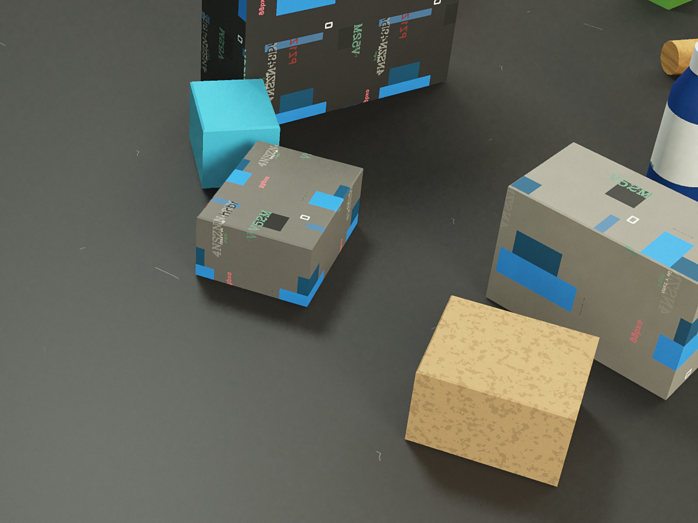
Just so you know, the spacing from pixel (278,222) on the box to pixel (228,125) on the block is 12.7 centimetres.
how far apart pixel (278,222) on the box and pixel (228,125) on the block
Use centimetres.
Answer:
12.7 centimetres
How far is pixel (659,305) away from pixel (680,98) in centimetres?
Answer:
24.4 centimetres
